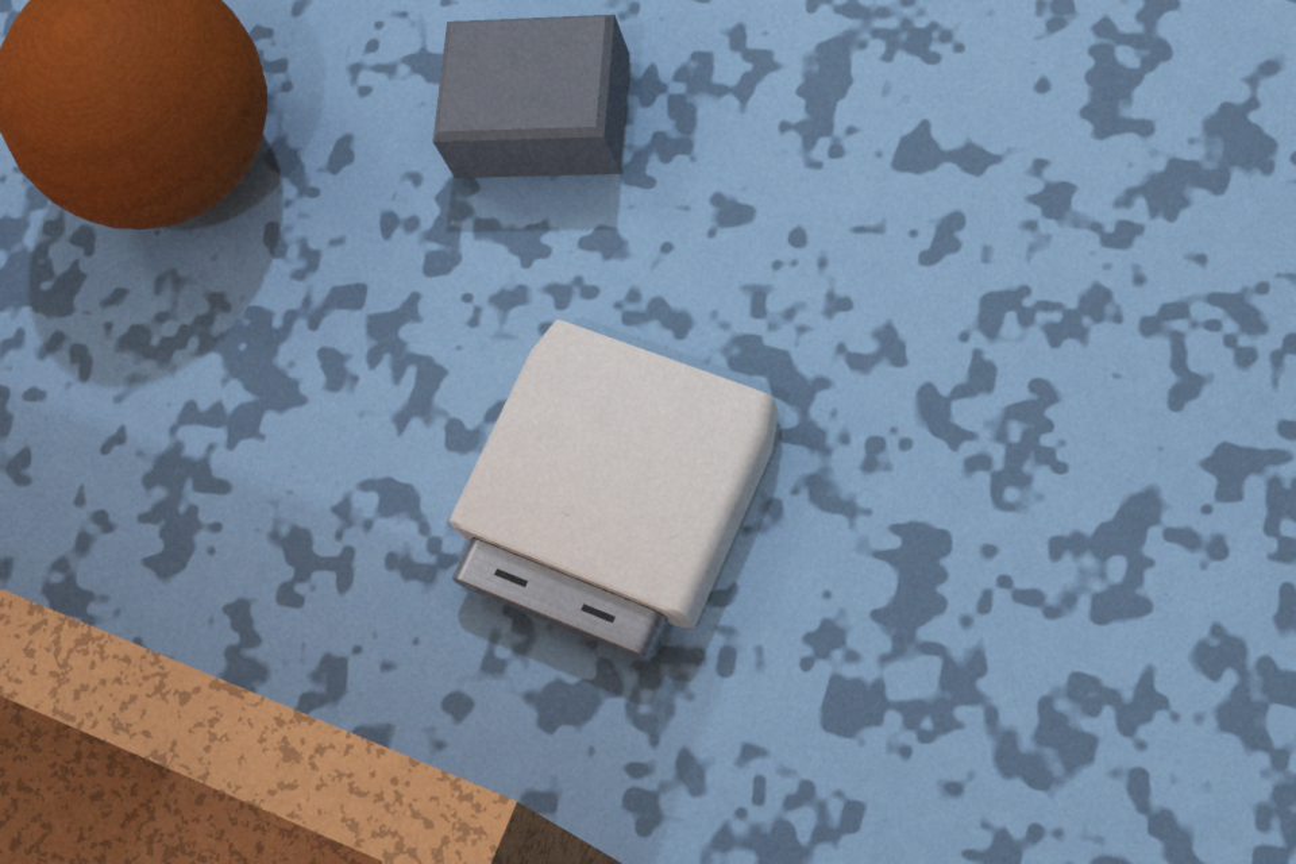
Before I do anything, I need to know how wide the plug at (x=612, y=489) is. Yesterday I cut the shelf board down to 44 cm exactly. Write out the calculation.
Depth ≈ 27.7 cm
Edge pixels: (490, 435), (731, 541)
Apparent span = √((731 - 490)² + (541 - 435)²) = 263 px
Focal length ≈ 1850 px
True span = depth × apparent span / focal length = 27.7 × 263 / 1850 = 3.9 cm
